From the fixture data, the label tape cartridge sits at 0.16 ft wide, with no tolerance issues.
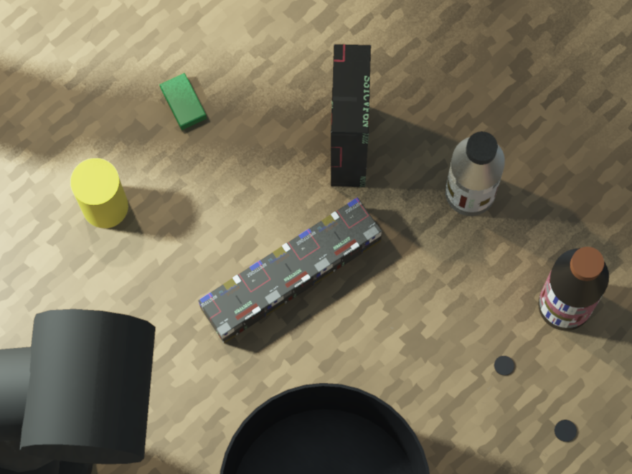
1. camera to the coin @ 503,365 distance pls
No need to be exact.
Somewhere near 6 ft.
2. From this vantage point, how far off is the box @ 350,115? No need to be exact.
About 6 ft.
